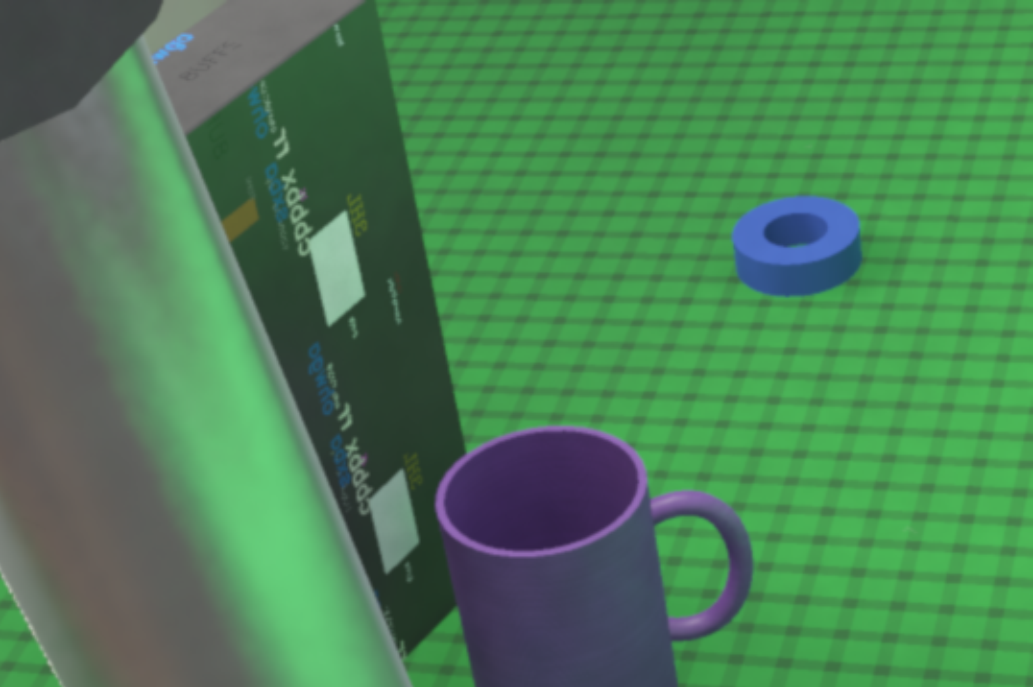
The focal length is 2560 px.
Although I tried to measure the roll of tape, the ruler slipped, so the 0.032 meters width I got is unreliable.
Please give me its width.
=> That'd be about 0.06 meters.
